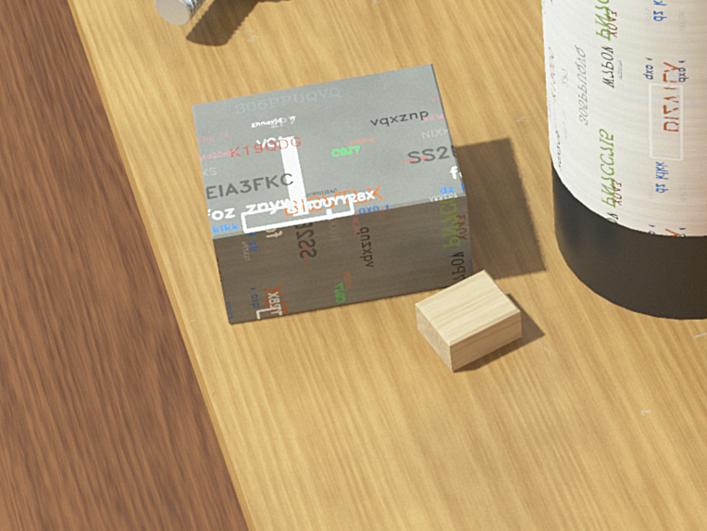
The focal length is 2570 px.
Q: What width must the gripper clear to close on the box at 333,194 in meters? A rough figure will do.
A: 0.08
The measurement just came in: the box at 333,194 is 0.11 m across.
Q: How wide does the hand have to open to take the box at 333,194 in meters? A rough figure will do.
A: 0.11
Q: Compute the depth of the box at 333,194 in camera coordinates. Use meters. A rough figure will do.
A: 1.11
